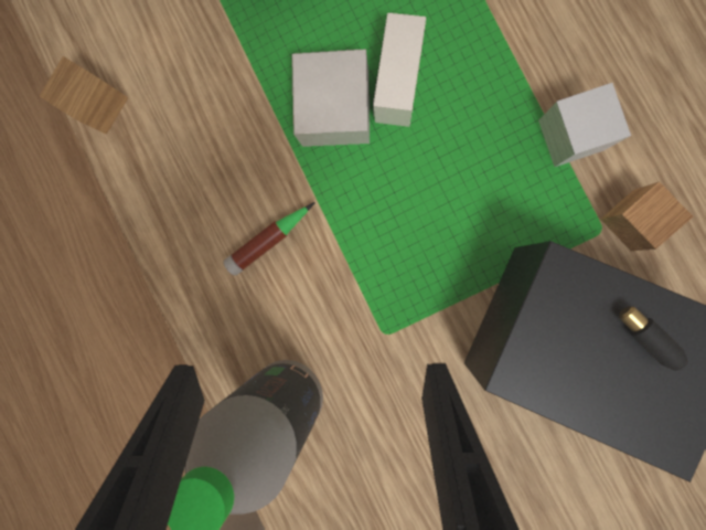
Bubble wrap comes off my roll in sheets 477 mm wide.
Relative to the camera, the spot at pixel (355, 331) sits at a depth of 393 mm.
